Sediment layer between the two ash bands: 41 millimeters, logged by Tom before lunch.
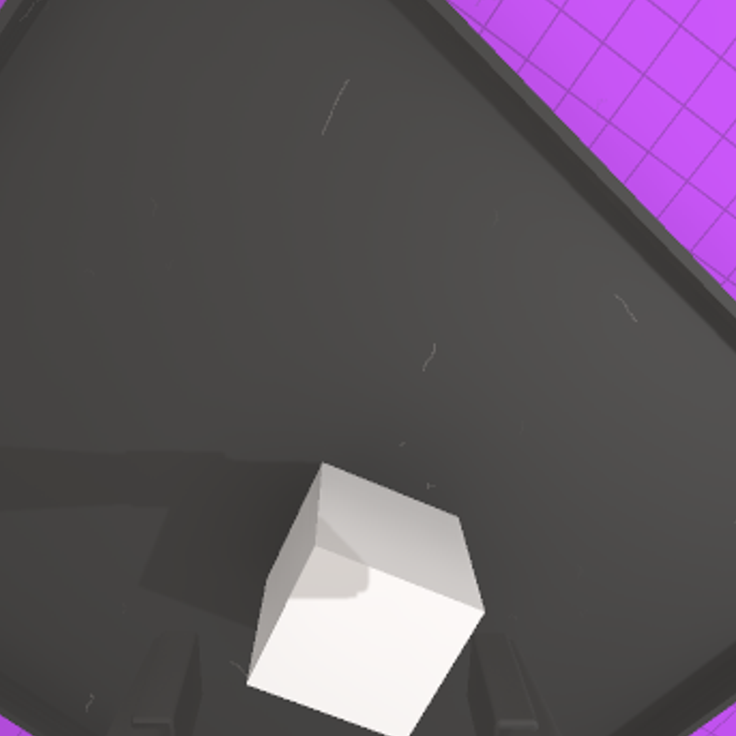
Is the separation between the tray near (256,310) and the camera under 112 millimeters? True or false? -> False
